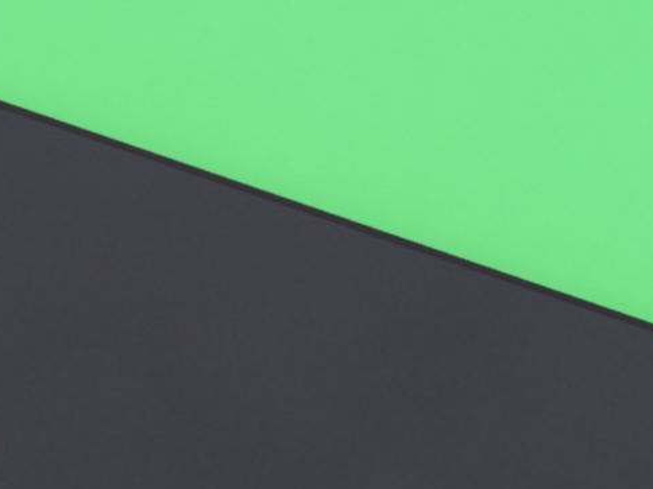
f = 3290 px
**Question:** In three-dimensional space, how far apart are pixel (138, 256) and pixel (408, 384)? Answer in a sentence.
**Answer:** The segment joining pixel (138, 256) and pixel (408, 384) has a length of 3.2 cm.

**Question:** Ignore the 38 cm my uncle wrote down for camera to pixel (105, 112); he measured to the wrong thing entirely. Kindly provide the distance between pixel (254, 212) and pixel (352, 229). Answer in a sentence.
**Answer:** Measured point to point, pixel (254, 212) and pixel (352, 229) are 1.1 cm apart.

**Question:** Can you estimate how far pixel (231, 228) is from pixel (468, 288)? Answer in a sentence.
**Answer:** In the real scene, pixel (468, 288) and pixel (231, 228) are separated by 2.6 cm, point to point.

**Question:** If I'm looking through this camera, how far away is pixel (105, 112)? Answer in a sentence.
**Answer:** The camera is separated from pixel (105, 112) by 36.3 cm.

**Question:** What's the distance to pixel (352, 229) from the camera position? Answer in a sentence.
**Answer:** Relative to the camera, pixel (352, 229) sits at a depth of 34.5 cm.

